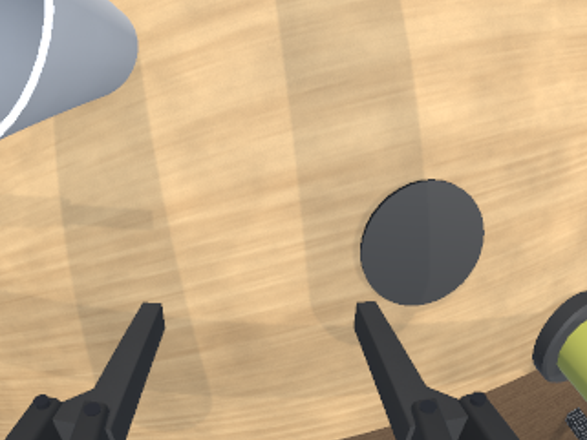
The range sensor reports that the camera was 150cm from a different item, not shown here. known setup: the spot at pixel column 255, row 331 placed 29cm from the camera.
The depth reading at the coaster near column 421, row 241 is 26.9cm.
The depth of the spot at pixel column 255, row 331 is 29cm.
